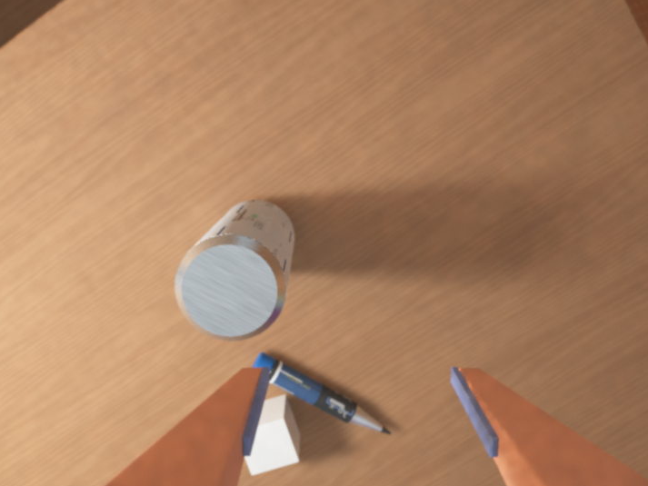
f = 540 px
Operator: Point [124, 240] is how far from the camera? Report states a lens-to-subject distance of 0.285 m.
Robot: 0.285 m
